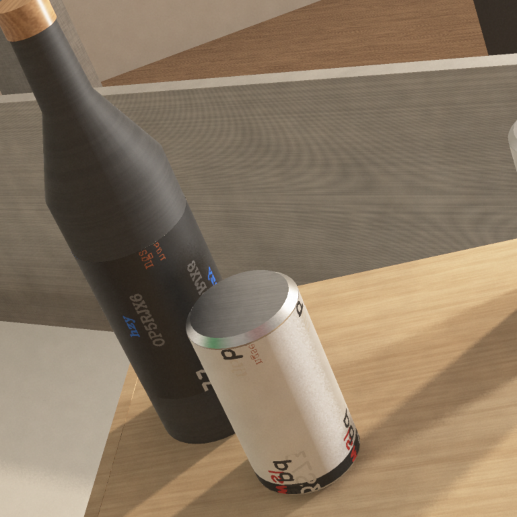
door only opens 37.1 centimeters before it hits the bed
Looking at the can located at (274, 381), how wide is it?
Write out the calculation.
Distance ≈ 66.2 cm
Endpoints: (223, 408), (326, 358)
Apparent size = sqrt((326 - 223)^2 + (408 - 358)^2) = 114 px
Focal length ≈ 1180 px
True size = distance * apparent size / focal length = 66.2 * 114 / 1180 = 6.4 cm
